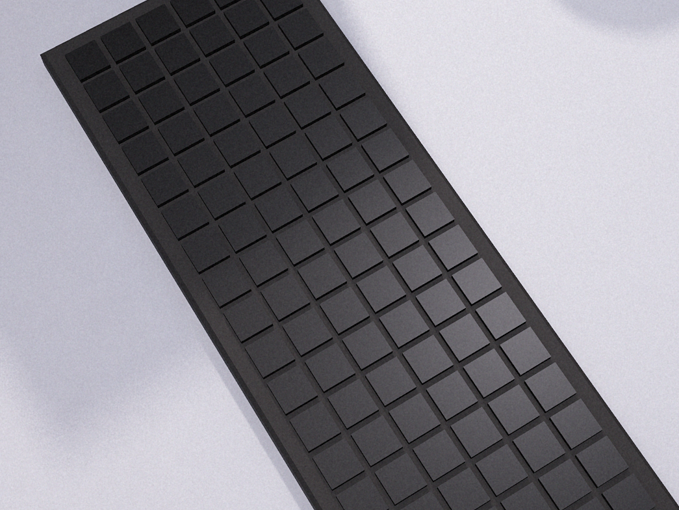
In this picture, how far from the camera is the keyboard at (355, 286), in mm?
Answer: 594mm.
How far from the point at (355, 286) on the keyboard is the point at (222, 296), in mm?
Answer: 59mm.
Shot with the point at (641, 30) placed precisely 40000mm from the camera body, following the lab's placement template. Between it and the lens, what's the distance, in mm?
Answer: Roughly 659mm. The 40000mm figure must have the wrong number or unit.
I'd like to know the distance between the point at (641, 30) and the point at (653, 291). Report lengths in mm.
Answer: 137mm.
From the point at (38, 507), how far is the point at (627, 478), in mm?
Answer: 250mm.
